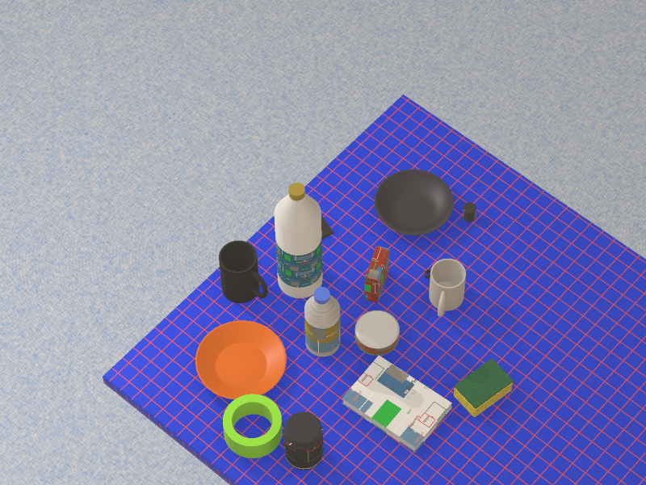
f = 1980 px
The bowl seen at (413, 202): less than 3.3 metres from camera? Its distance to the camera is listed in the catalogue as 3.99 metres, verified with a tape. No.
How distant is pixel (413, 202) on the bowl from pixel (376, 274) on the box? 0.25 metres.
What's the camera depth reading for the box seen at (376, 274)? 3.8 metres.
